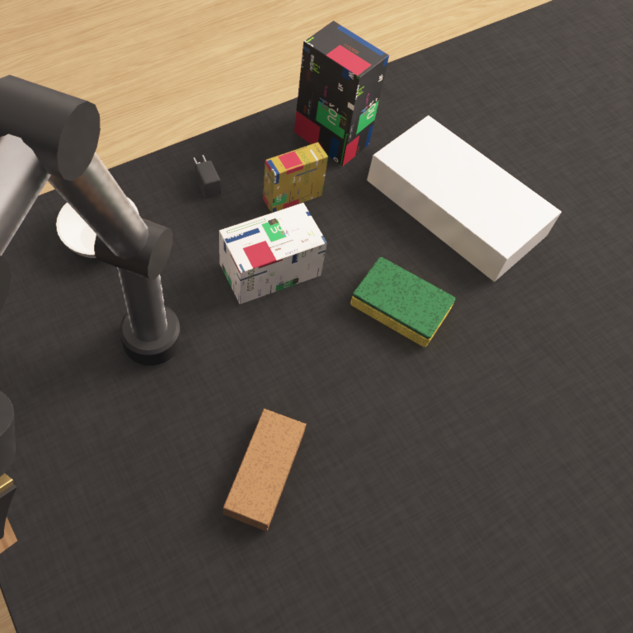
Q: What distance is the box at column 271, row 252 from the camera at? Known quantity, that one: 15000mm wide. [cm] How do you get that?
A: 15000mm can't be right, so I'll go by the picture.
Real span ≈ 12.8 cm
Endpoints: (222, 269), (321, 234)
Apparent span = √((321 - 222)² + (269 - 234)²) = 105 px
Focal length ≈ 740 px
Depth = focal length × real span / apparent span = 740 × 12.8 / 105 = 90.2 cm
